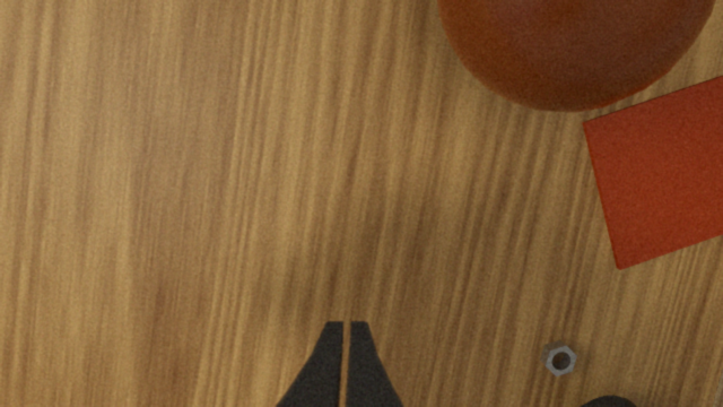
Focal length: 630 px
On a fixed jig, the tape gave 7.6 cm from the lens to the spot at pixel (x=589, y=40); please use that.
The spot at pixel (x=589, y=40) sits 7.6 cm from the camera.
